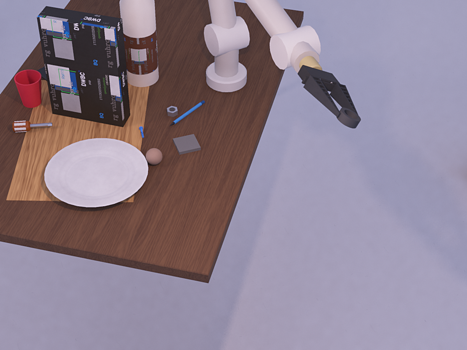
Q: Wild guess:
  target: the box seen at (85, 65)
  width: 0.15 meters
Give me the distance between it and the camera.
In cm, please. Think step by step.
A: Physical span ≈ 20.5 cm
Edges: (45, 69), (125, 62)
Apparent span = √((125 - 45)² + (69 - 62)²) = 80 px
Focal length ≈ 880 px
Distance from the camera = focal length · physical span / apparent span = 880 · 20.5 / 80 = 225.5 cm
